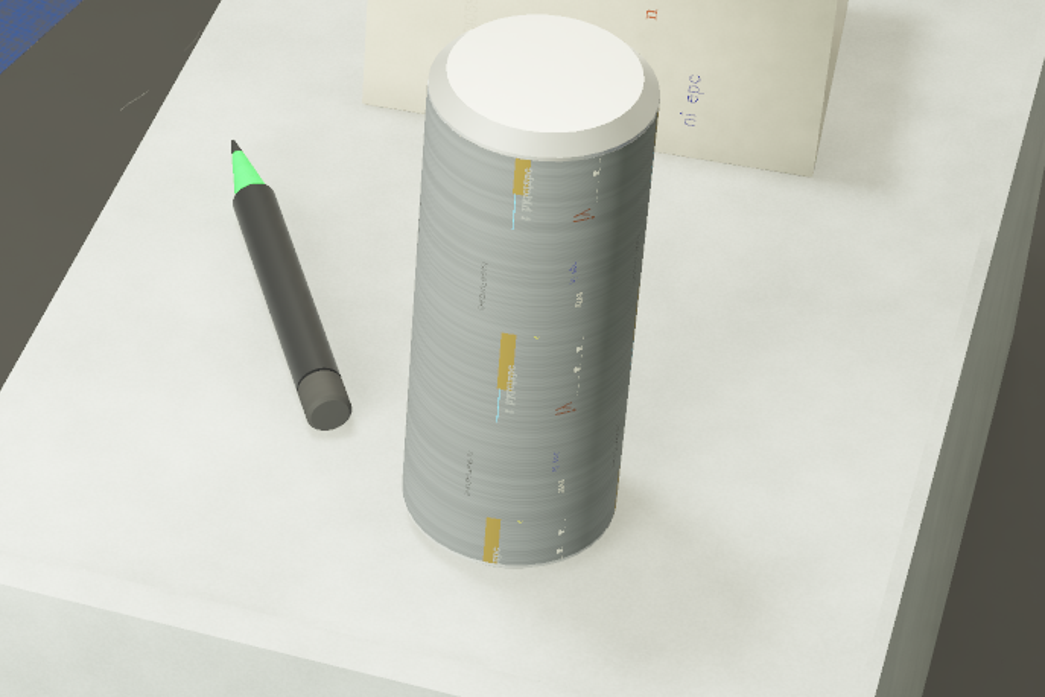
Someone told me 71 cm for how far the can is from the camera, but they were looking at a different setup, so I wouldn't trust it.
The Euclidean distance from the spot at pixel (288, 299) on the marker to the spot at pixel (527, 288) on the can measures 13 cm.
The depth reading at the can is 88 cm.
